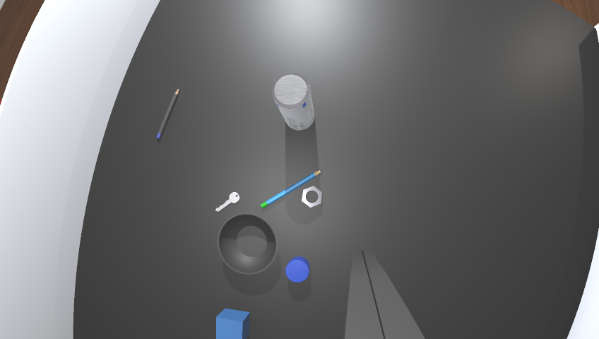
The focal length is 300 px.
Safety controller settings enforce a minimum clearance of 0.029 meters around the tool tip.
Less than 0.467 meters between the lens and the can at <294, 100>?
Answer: Yep
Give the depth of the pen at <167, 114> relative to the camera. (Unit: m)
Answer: About 0.548 meters
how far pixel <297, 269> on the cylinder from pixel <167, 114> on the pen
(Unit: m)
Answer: About 0.385 meters
